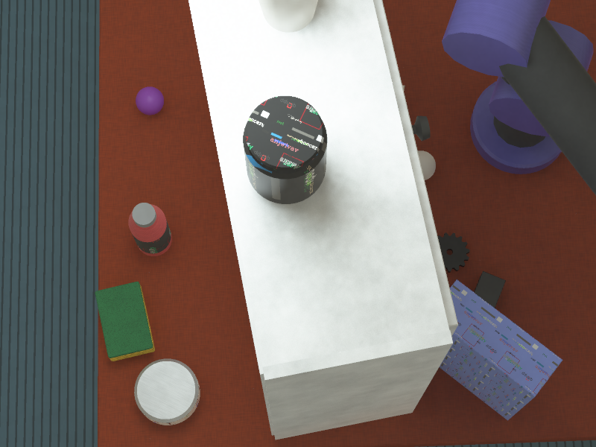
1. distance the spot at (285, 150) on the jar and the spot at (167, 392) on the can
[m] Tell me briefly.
About 0.62 m, straight-line.
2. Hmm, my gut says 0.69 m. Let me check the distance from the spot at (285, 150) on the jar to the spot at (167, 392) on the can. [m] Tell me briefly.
Looks like 0.62 m.
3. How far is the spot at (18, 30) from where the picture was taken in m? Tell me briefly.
2.9 m from the camera.
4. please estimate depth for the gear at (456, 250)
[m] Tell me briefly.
1.83 m.
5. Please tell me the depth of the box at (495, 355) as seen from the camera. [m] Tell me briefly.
Somewhere near 1.58 m.
